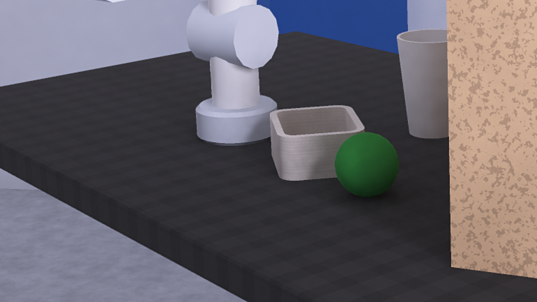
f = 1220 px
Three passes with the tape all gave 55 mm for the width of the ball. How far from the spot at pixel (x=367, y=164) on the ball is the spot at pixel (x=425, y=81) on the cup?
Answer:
202 mm
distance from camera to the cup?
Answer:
1224 mm
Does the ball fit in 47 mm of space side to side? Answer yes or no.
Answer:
no
